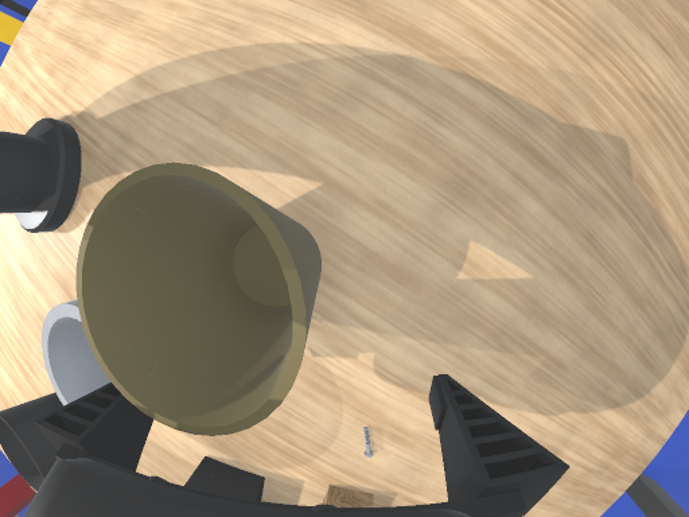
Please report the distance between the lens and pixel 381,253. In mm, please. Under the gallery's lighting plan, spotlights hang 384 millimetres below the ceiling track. 164 millimetres
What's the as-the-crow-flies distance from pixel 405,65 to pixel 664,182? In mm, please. 200 millimetres
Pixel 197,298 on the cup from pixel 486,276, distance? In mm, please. 144 millimetres
